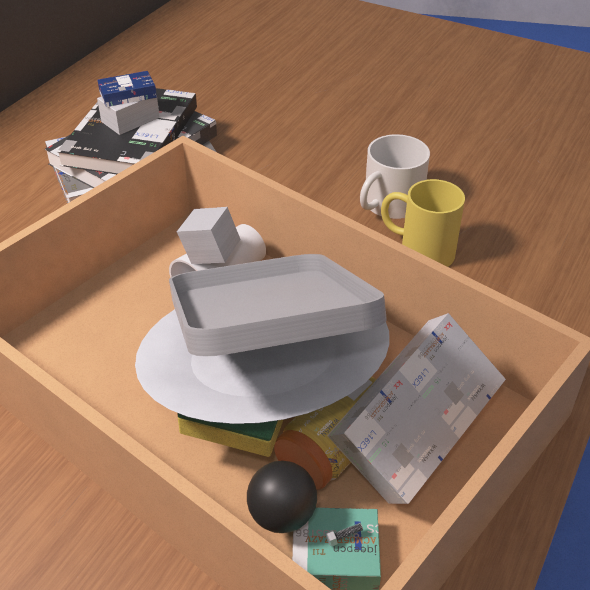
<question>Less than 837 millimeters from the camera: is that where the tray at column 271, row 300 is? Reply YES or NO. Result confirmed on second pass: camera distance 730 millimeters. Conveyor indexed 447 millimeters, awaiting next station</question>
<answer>YES</answer>
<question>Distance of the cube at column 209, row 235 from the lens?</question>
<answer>816 millimeters</answer>
